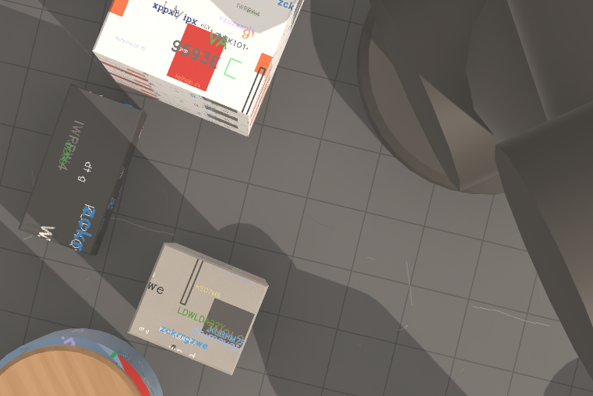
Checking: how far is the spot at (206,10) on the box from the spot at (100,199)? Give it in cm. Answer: Roughly 16.9 cm in a straight line.
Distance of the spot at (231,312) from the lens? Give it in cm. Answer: Looks like 98.4 cm.
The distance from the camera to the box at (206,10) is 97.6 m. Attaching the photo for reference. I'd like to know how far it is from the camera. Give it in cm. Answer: Roughly 97.6 cm. The 97.6 m figure must have the wrong number or unit.
